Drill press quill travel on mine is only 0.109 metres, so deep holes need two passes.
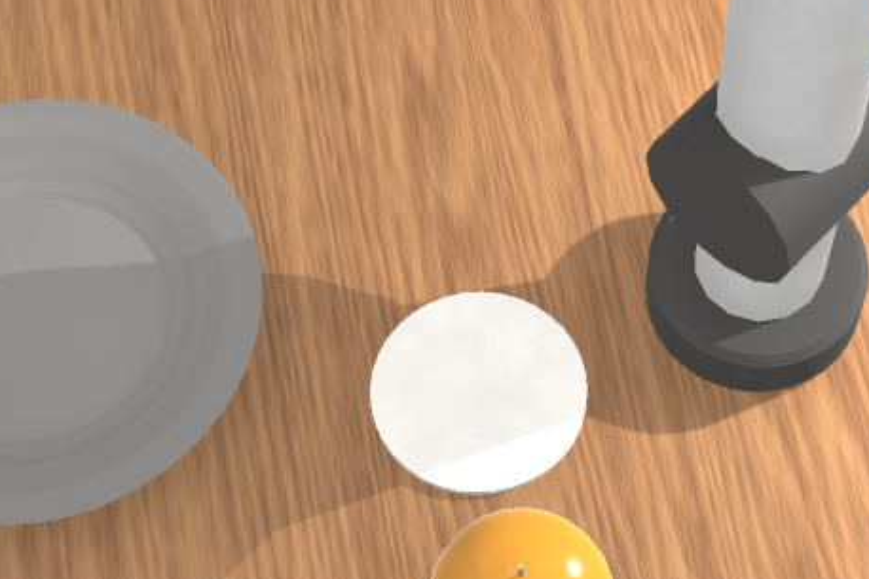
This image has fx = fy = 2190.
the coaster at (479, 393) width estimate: 0.097 metres
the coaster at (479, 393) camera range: 0.978 metres
